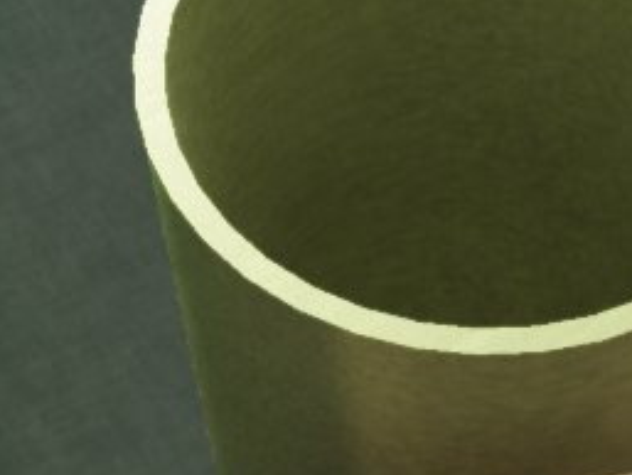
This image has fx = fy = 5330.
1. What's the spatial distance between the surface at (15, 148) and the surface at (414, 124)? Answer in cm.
8 cm
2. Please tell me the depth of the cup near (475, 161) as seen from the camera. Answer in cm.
59 cm
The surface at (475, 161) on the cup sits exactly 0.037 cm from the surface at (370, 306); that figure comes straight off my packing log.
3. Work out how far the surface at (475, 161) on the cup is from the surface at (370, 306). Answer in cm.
About 2.4 cm, going by the photo. Is 0.037 cm a typo?
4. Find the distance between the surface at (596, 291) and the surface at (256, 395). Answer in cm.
7 cm
